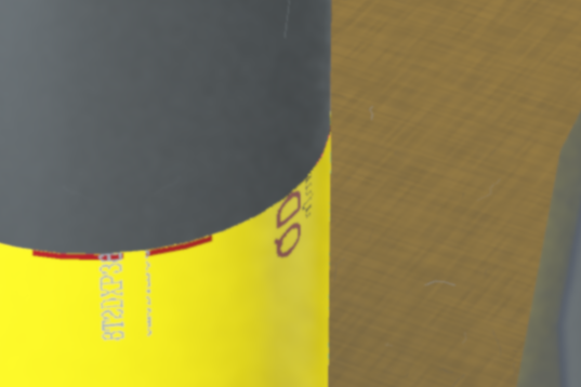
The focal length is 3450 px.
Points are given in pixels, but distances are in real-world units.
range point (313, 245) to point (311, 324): 1.6 centimeters.
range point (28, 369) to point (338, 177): 27.3 centimeters.
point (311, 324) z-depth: 57.3 centimeters.
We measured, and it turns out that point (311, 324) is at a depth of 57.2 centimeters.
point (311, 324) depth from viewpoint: 57.2 centimeters.
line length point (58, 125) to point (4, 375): 5.1 centimeters.
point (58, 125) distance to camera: 52.2 centimeters.
